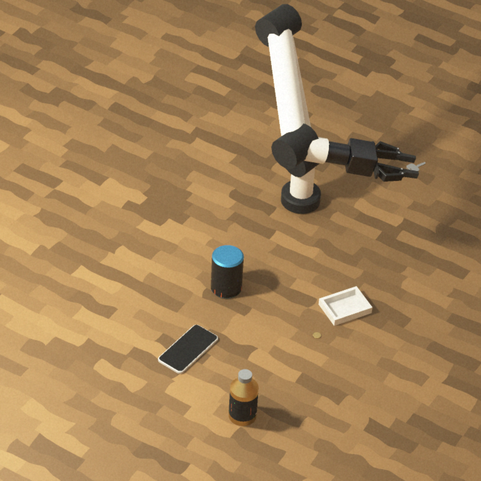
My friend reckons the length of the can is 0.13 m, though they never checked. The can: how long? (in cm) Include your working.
Depth ≈ 421.8 cm
Edges: (225, 297), (228, 245)
Size in pixels = √((228 - 225)² + (297 - 245)²) = 52 px
Focal length ≈ 1810 px
Actual size = depth · size in pixels / focal length = 421.8 · 52 / 1810 = 12.1 cm
